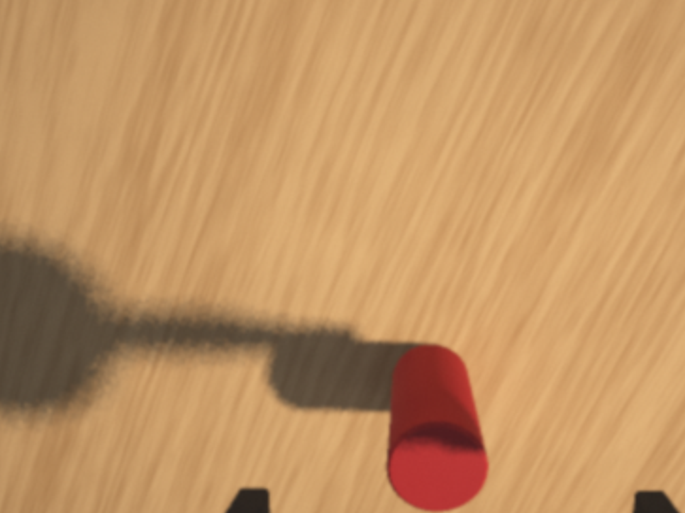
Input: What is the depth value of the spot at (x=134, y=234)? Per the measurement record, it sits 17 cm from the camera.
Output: 17 cm.
